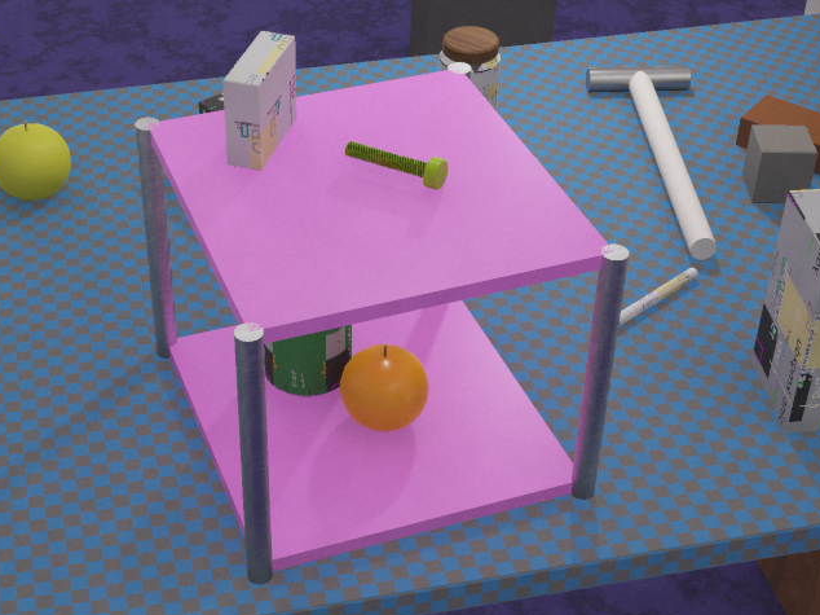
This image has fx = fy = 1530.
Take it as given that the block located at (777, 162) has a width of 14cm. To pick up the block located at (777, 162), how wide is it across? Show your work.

Actual span ≈ 14.0 cm, as given
Answer: 14.0 cm
